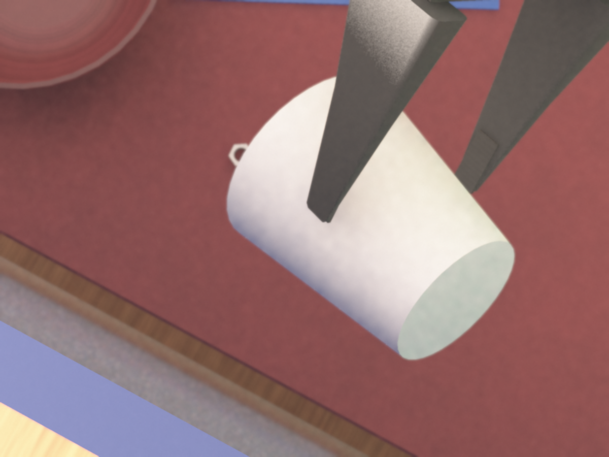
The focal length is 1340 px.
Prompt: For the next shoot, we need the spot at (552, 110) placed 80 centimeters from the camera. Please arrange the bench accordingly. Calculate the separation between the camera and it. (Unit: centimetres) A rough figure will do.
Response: 82 centimeters

